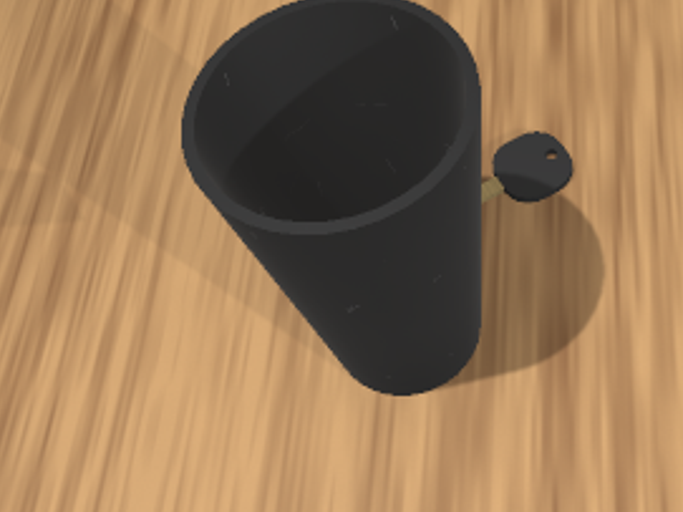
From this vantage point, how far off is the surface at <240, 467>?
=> approximately 11.6 in
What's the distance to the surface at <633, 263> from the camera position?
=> approximately 11.8 in
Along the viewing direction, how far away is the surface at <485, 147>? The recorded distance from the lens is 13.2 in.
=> 13.2 in
